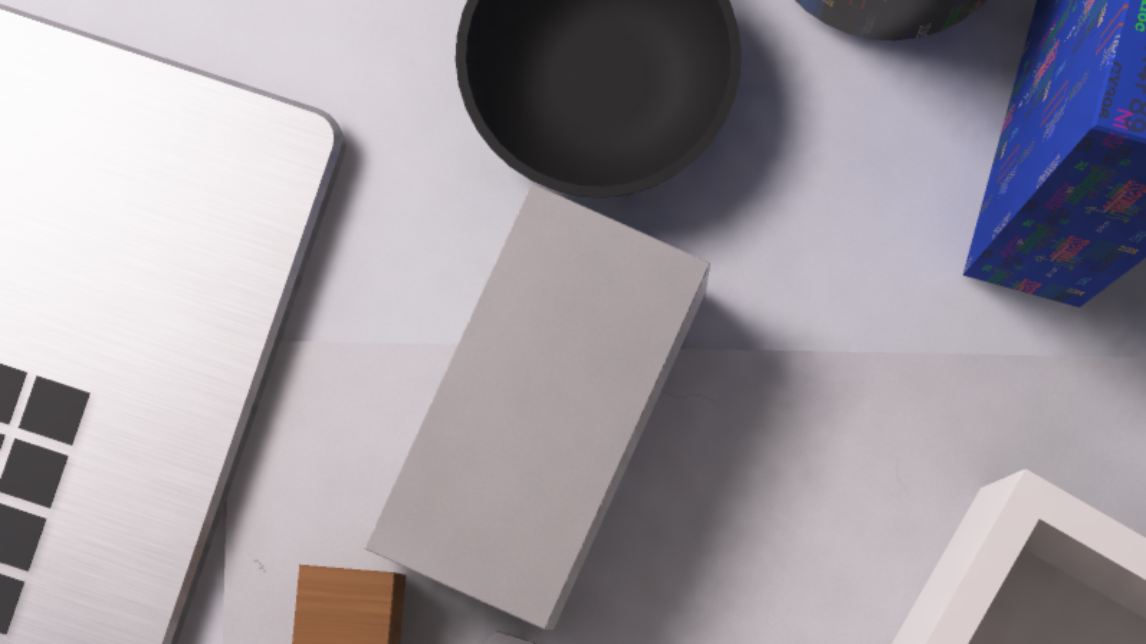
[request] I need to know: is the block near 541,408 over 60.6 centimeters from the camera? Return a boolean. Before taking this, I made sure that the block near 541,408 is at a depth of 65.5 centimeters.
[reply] true
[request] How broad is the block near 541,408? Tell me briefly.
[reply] 6.3 centimeters
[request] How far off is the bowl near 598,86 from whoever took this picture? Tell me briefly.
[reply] The camera is 71.3 centimeters from the bowl near 598,86.
